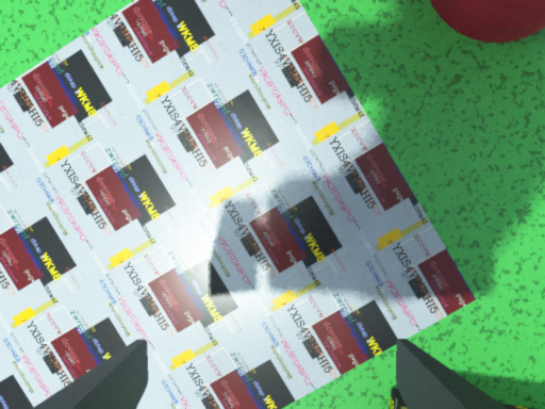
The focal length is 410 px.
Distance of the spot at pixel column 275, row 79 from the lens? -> approx. 7.8 in
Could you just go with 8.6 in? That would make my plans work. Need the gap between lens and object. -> approx. 7.8 in
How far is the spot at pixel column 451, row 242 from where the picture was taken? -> approx. 7.8 in
